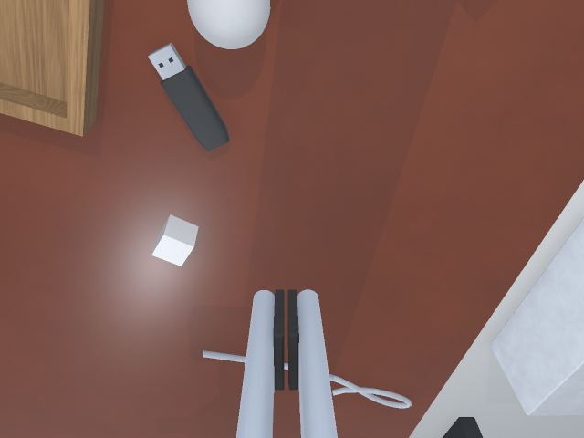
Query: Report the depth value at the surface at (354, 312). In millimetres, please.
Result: around 306 mm
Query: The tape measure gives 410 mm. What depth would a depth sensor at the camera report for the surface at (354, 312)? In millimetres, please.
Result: 410 mm
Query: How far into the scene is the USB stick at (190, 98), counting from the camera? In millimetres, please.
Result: around 241 mm
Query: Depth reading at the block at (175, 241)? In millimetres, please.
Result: around 298 mm
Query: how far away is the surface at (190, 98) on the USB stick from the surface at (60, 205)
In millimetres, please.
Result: around 152 mm
